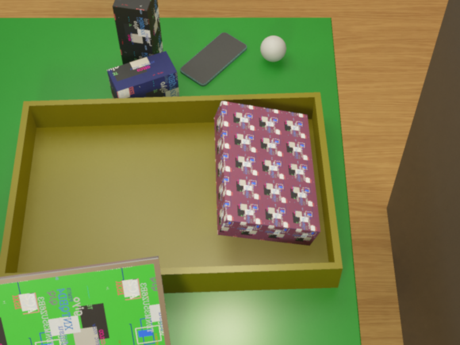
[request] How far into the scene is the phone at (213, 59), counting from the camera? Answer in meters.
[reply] 1.73 metres
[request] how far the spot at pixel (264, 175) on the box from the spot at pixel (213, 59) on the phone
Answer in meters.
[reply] 0.38 metres
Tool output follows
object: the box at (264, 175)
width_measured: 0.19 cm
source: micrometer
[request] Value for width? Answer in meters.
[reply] That 0.19 cm doesn't fit this picture. I'd estimate 0.19 metres.
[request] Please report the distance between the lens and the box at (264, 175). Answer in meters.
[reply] 1.46 metres
